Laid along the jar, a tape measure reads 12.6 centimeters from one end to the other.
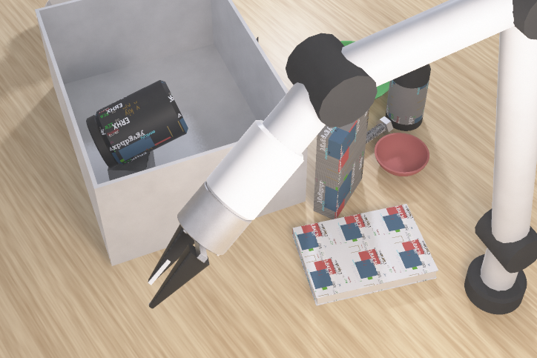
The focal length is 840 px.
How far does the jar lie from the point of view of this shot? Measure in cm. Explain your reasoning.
Physical span ≈ 12.6 cm, as given
Endpoints: (95, 145), (176, 104)
Span in the image = √((176 - 95)² + (145 - 104)²) = 91 px
Depth = focal length · physical span / span in the image = 840 · 12.6 / 91 = 116.3 cm
